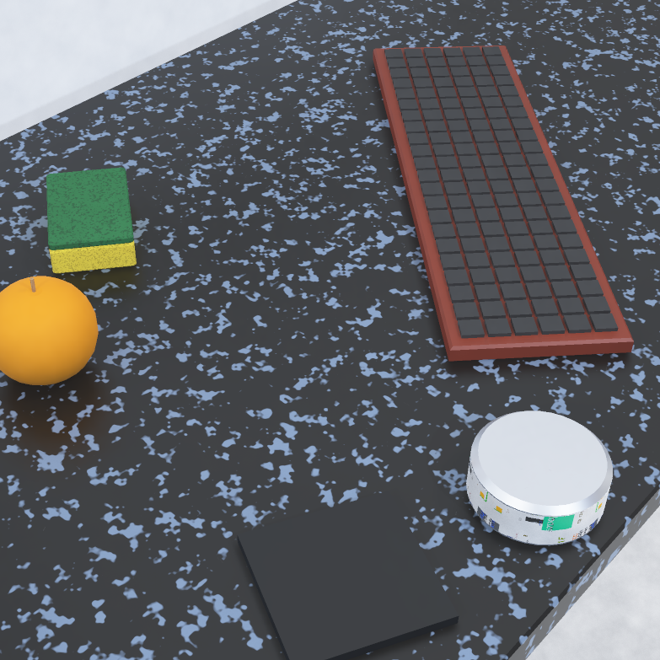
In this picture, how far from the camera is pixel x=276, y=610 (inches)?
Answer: 25.6 inches
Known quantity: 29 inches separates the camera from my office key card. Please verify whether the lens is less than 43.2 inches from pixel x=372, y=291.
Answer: yes
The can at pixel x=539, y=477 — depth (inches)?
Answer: 27.2 inches
